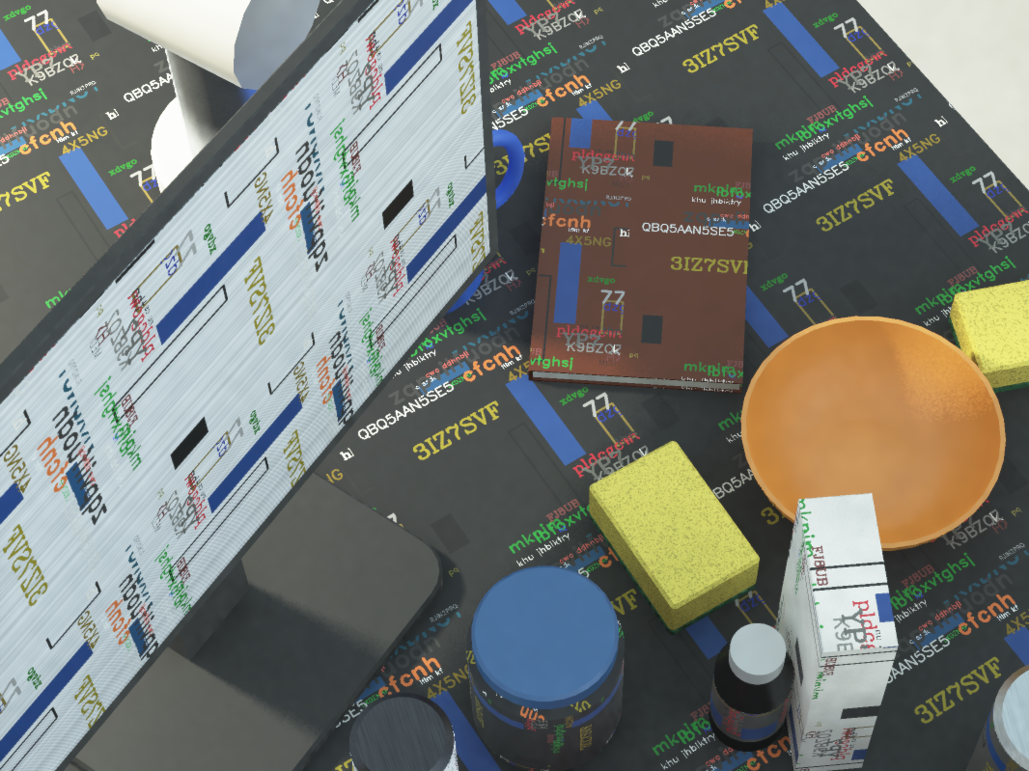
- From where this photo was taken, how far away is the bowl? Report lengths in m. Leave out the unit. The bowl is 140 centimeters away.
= 1.4
